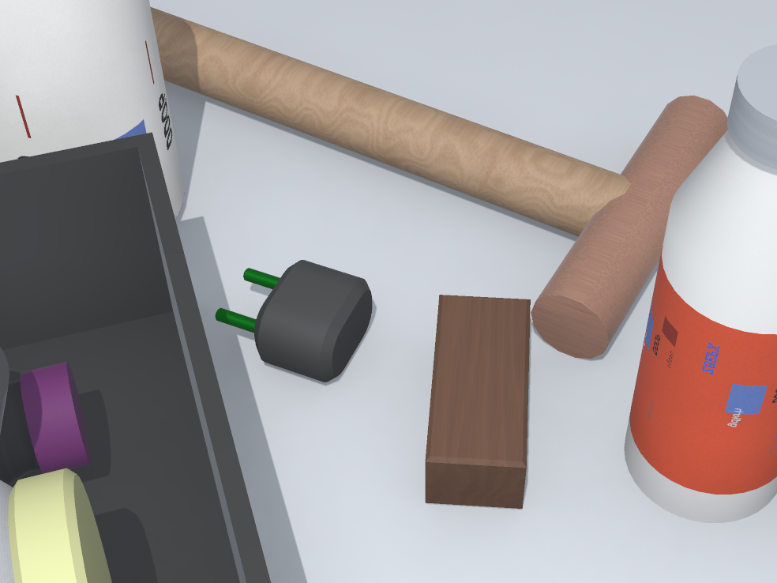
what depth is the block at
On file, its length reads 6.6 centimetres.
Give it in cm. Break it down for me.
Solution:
True size = 6.6 cm (your figure)
Edges: (473, 505), (484, 297)
Apparent size = √((484 - 473)² + (505 - 297)²) = 208 px
Focal length ≈ 1320 px
Distance = focal length · true size / apparent size = 1320 · 6.6 / 208 = 41.9 cm
